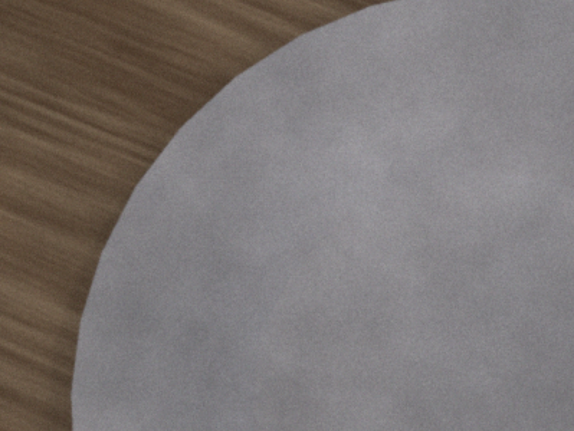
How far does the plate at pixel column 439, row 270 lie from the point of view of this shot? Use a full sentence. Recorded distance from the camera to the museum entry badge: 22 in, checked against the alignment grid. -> The depth of the plate at pixel column 439, row 270 is 7.7 in.
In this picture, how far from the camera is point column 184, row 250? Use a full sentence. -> The distance from the camera to point column 184, row 250 is 7.5 in.
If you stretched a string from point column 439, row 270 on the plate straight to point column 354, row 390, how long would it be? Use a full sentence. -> Going straight from point column 439, row 270 on the plate to point column 354, row 390 covers 1.8 in.
